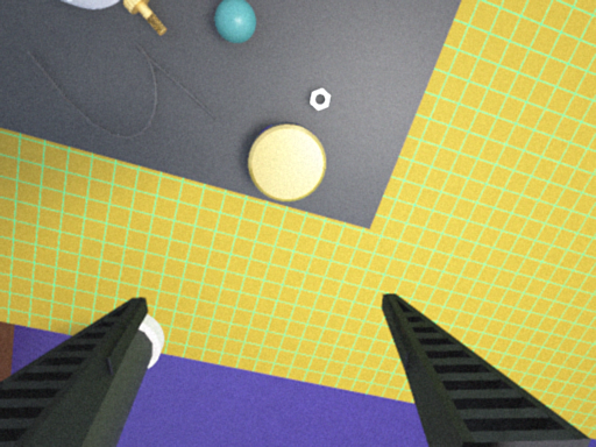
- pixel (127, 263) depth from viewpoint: 488 mm.
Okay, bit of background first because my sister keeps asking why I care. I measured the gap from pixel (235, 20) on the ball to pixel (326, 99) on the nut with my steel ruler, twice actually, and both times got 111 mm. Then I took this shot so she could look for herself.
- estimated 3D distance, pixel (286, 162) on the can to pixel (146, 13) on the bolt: 182 mm.
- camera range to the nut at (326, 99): 386 mm.
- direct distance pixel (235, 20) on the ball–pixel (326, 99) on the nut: 111 mm.
